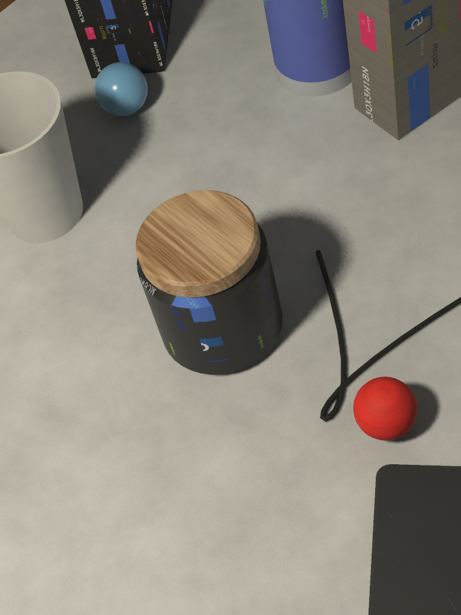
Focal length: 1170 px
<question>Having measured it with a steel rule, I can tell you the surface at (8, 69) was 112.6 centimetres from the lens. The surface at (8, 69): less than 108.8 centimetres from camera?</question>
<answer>no</answer>
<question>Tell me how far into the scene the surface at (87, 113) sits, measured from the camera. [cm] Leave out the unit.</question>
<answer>107.1</answer>
